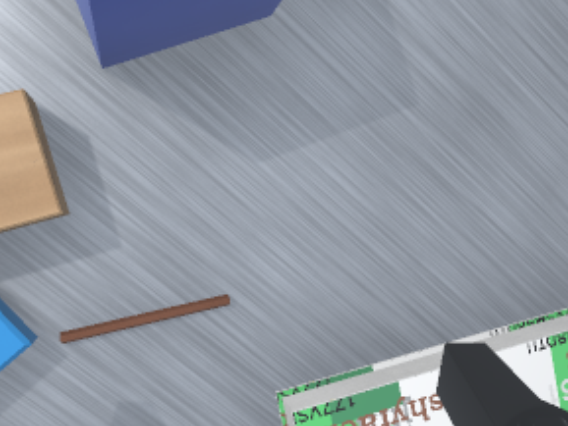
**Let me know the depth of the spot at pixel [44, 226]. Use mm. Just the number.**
151

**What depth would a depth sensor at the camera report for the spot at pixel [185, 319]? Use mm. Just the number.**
162

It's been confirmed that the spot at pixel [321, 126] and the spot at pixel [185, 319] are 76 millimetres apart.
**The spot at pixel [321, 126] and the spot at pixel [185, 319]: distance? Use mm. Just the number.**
76

